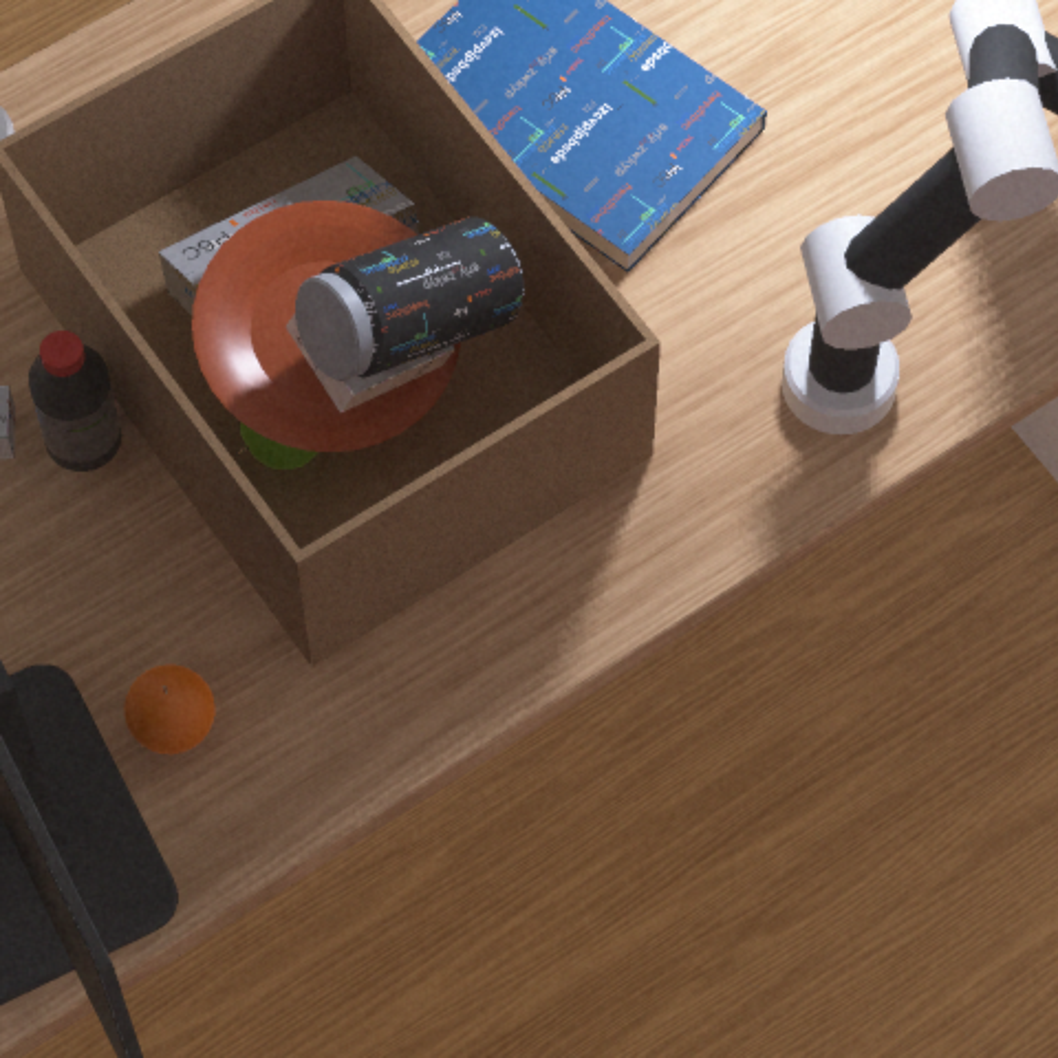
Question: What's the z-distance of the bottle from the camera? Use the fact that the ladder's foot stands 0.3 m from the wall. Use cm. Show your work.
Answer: Physical size: about 5.4 cm
Opposite edges: (37, 410), (112, 391)
Size in the image = sqrt((112 - 37)^2 + (410 - 391)^2) = 77 px
Focal length: about 3410 px
Depth = focal length * physical size / size in the image = 3410 * 5.4 / 77 = 239.1 cm
